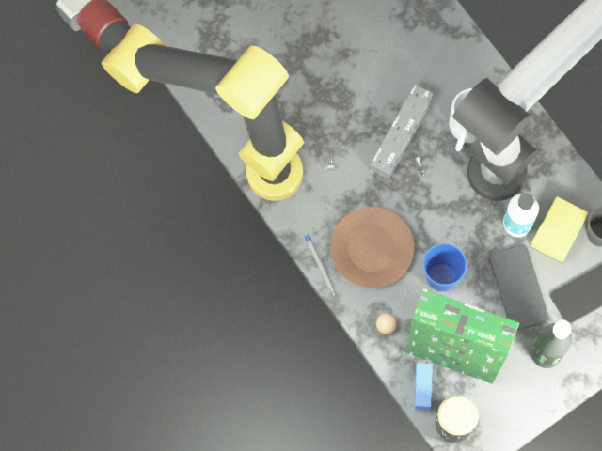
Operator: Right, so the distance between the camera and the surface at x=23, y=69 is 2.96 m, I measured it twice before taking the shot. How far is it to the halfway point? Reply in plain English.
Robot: That would be 1.48 m.
